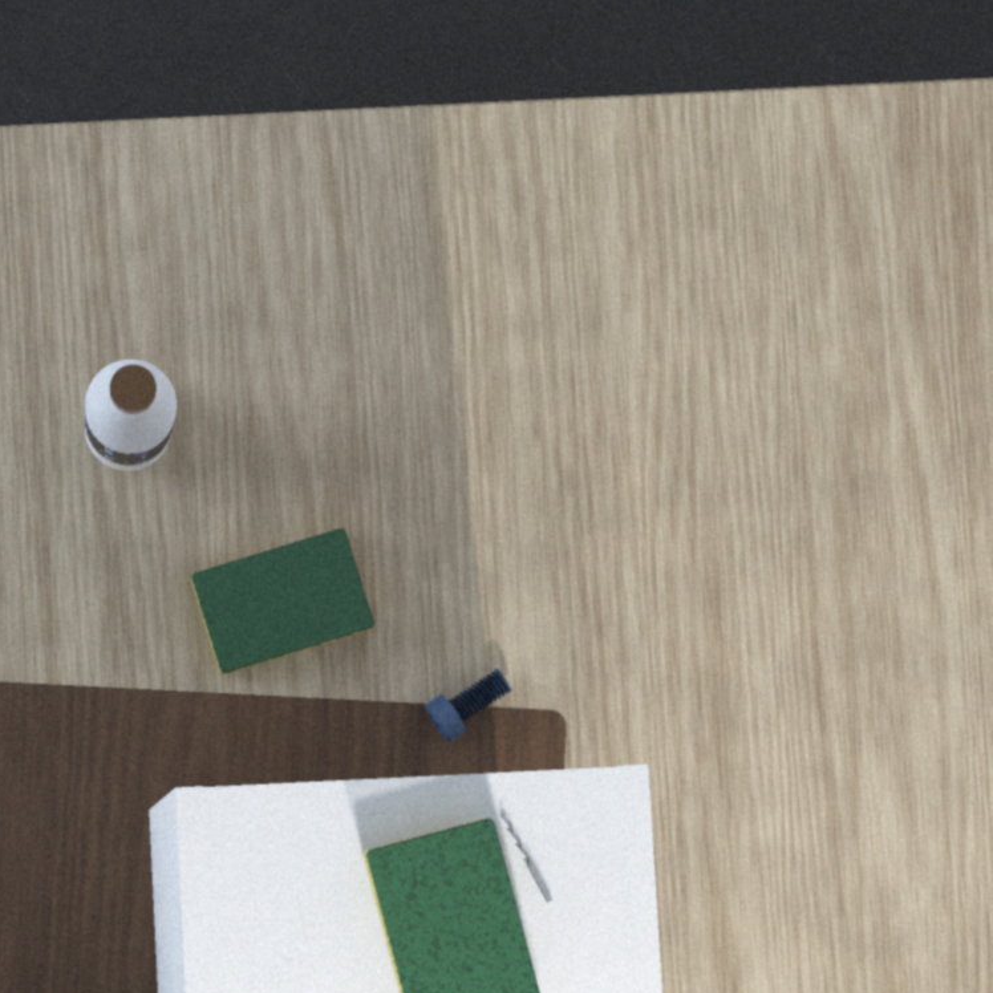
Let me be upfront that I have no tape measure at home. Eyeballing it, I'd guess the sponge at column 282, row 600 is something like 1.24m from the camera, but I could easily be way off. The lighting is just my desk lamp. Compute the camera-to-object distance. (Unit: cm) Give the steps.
Physical size ≈ 7.1 cm
Edges: (267, 551), (297, 650)
Apparent size = √((297 - 267)² + (650 - 551)²) = 103 px
Focal length ≈ 4020 px
Depth = focal length × physical size / apparent size = 4020 × 7.1 / 103 = 277.1 cm
